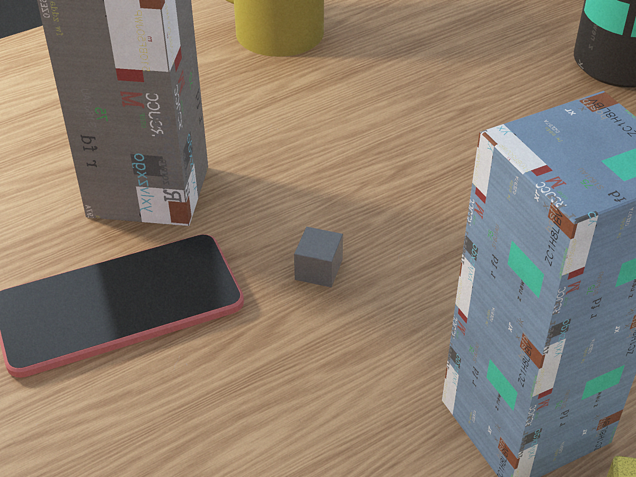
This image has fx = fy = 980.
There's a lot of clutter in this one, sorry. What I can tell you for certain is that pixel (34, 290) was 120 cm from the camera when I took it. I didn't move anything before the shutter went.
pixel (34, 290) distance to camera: 120 cm
